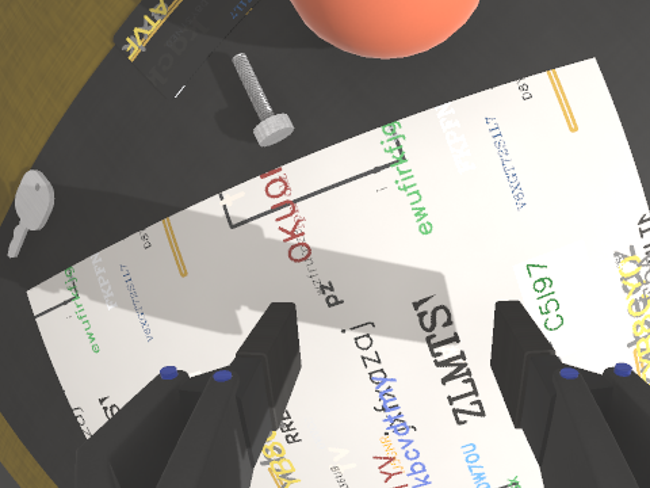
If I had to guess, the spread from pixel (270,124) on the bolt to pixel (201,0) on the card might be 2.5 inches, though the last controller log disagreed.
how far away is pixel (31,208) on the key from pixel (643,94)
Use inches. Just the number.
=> 11.4
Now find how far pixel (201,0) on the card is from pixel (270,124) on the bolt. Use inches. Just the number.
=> 3
